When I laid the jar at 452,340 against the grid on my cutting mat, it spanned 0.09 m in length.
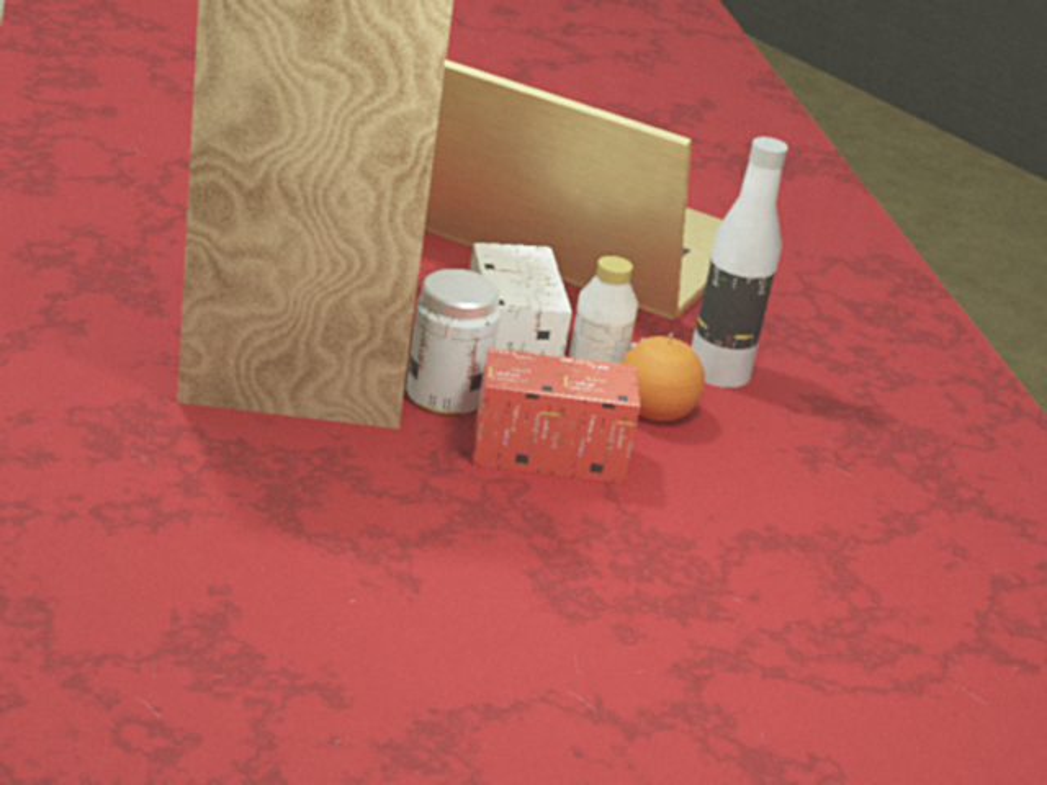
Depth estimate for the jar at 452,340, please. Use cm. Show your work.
Real size = 9.0 cm, as given
Opposite edges: (443, 414), (464, 270)
Size in the image = √((464 - 443)² + (414 - 270)²) = 146 px
Focal length ≈ 1840 px
Depth = focal length × real size / size in the image = 1840 × 9.0 / 146 = 113.4 cm
